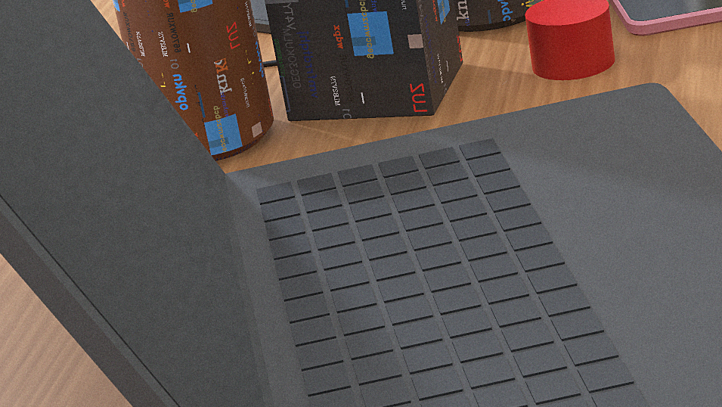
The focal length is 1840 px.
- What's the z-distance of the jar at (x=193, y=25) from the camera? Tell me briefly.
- The distance between the lens and the jar at (x=193, y=25) is 87 cm.
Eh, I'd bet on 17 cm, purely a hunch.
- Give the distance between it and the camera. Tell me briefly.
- In camera coordinates, the jar at (x=193, y=25) has a depth of 87 cm.
